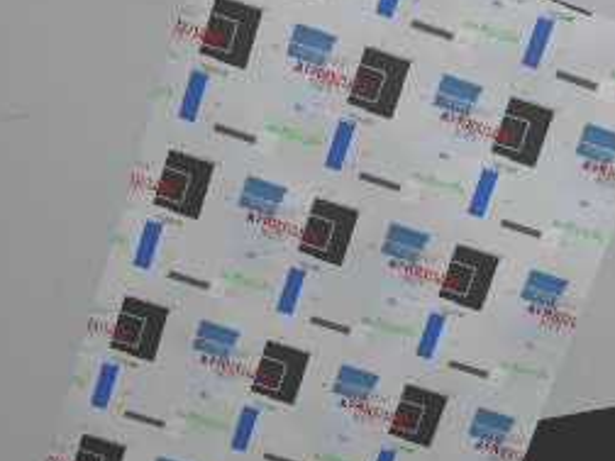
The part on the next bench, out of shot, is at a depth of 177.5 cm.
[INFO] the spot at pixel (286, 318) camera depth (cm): 24.4
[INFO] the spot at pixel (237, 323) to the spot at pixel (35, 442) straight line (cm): 10.8
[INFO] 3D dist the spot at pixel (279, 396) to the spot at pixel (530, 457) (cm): 12.2
